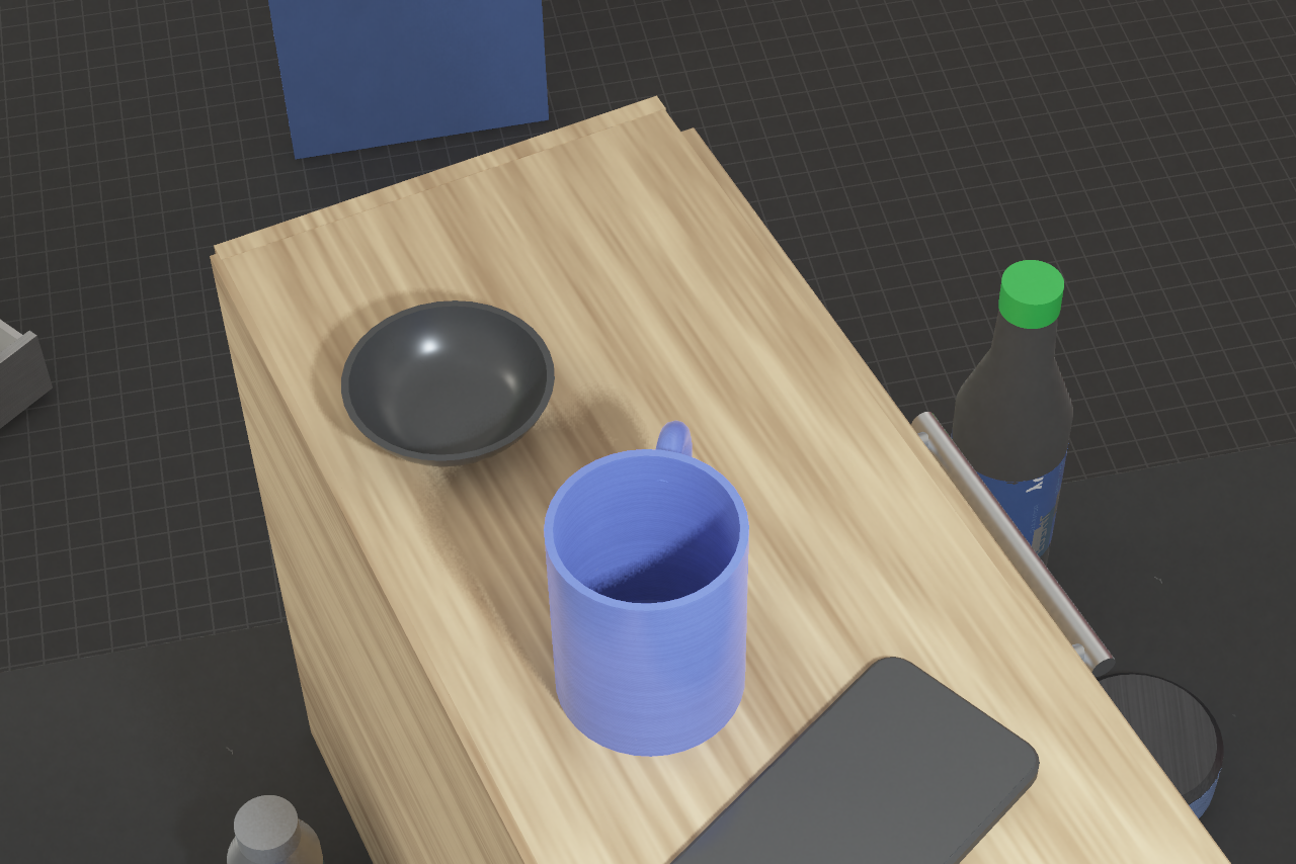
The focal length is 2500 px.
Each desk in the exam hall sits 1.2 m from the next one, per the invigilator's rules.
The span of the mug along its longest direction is 0.11 m.
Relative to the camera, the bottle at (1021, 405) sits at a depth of 1.24 m.
